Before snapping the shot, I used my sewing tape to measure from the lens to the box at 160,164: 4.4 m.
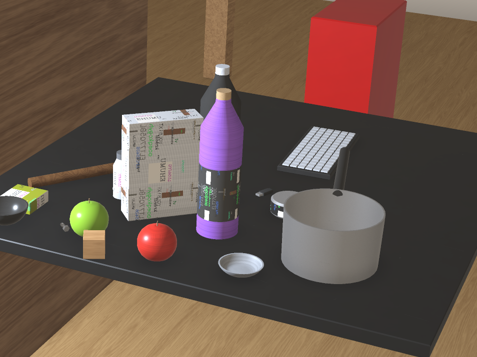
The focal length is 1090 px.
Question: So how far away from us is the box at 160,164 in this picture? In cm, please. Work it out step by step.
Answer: Depth = 440.0 cm (your figure)
So the depth is 440.0 cm.
